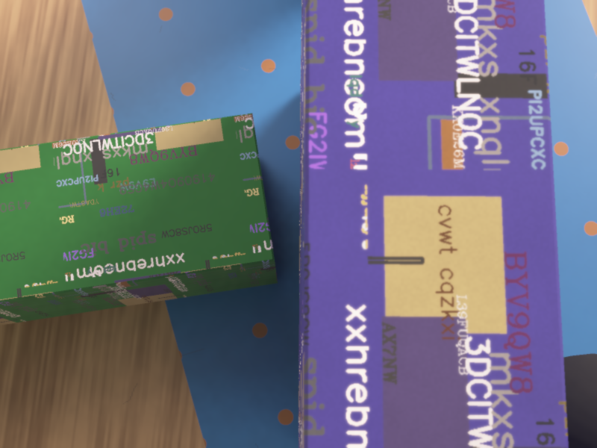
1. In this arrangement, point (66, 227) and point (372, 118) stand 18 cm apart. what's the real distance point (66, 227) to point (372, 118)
18 cm
